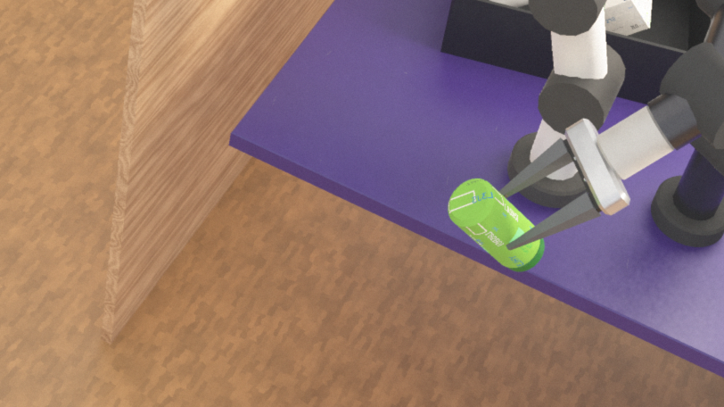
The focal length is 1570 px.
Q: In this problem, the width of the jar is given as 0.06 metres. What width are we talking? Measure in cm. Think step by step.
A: Physical span: about 6.0 cm (from the question)
So the width is 6.0 cm.
